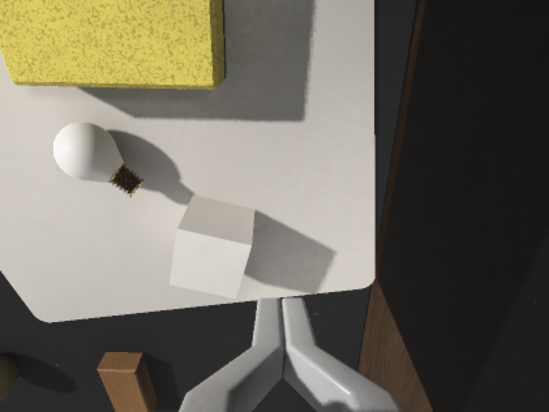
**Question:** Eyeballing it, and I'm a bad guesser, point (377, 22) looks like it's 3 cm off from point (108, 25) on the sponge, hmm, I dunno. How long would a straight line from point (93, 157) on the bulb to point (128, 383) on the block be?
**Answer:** The distance is about 21 cm.

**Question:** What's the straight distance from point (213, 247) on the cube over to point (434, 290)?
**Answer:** That's roughly 86.5 cm.

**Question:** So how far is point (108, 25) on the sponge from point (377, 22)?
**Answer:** Around 12 cm.

